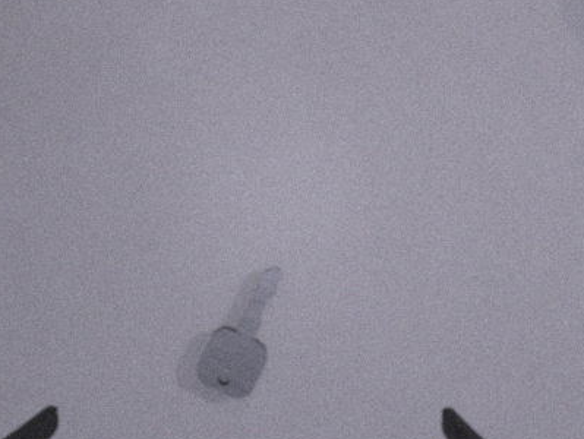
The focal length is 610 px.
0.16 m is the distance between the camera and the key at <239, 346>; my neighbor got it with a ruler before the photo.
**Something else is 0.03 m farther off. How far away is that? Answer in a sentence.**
That comes to 0.19 m.

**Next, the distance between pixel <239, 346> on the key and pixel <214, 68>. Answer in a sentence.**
It comes to 0.073 m.

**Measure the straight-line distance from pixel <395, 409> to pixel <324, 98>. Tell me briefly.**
0.085 m

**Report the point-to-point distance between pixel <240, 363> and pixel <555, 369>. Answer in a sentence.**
I get 0.085 m.

